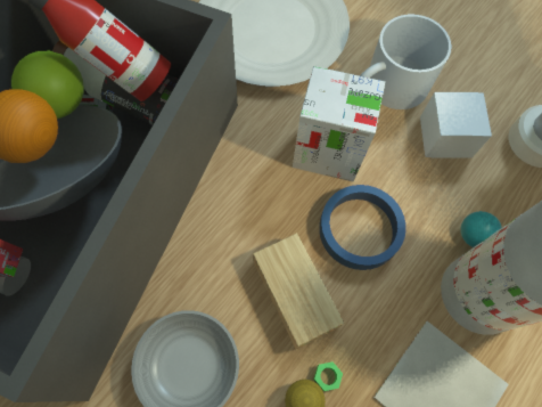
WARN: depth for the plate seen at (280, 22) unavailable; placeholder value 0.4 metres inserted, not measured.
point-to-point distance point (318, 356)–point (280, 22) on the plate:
0.44 metres
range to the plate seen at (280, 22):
0.69 metres
